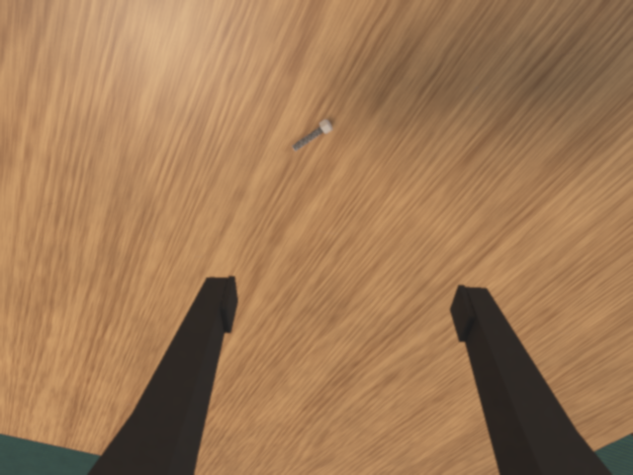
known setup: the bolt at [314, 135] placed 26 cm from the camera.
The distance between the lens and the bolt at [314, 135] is 26 cm.
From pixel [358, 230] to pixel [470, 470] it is 43.8 cm.
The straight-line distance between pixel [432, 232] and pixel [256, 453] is 39.3 cm.
